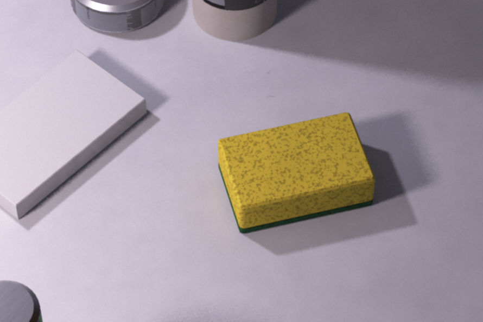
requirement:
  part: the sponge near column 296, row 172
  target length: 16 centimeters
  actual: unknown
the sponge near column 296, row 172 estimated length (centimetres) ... 12
